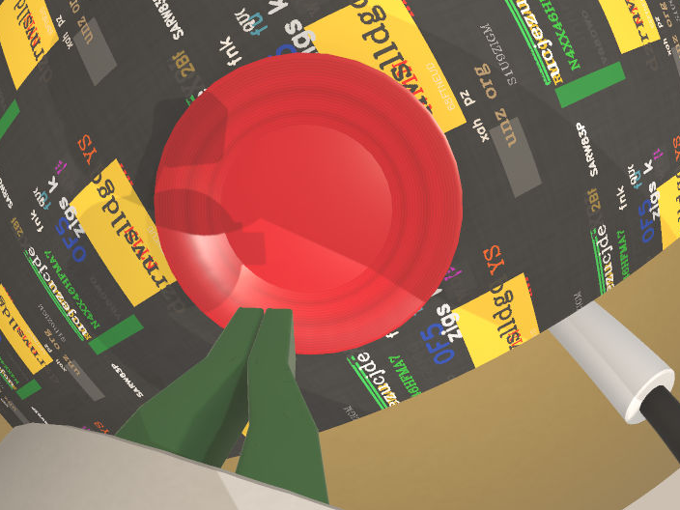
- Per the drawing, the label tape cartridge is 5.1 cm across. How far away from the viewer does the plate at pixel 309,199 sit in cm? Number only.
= 22.8
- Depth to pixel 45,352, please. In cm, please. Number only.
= 28.4
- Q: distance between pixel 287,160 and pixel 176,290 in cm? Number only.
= 13.5
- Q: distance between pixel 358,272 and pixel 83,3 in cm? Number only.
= 30.8
